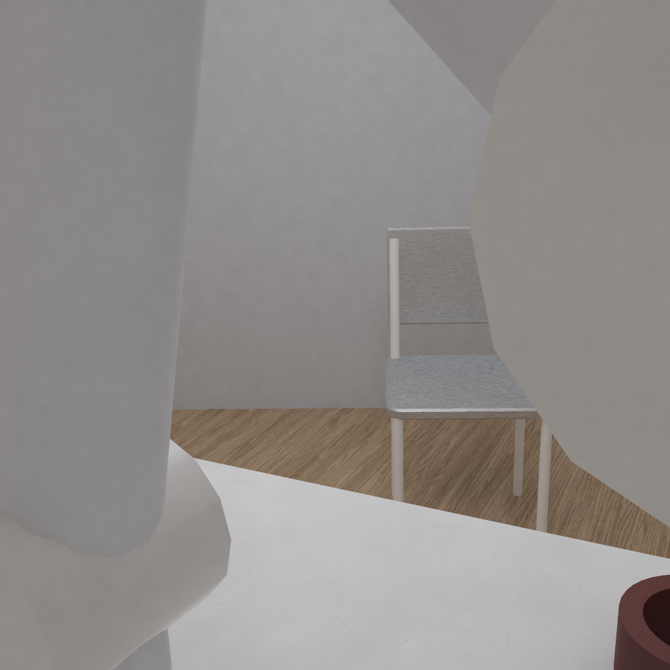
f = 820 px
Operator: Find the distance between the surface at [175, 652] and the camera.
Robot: 0.591 m, roughly.
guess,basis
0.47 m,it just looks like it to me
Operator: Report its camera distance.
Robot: Around 0.591 m.
